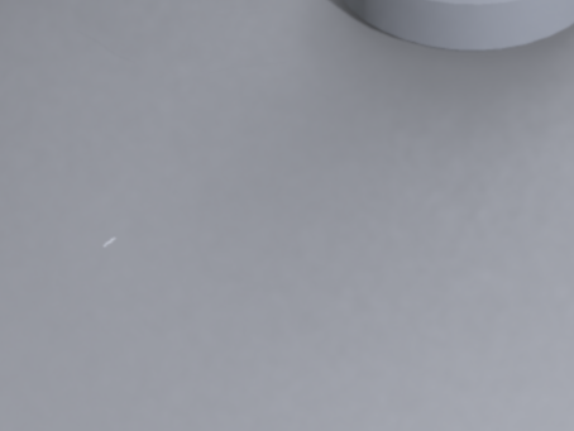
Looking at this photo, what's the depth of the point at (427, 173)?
Maybe 1.4 metres.
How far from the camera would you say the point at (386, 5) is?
Somewhere near 1.4 metres.
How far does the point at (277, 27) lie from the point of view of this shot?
I'd estimate 1.5 metres.
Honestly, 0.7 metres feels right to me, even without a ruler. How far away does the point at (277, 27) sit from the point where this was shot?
The point at (277, 27) sits about 1.5 metres away.
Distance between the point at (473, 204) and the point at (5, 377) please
About 0.2 metres.
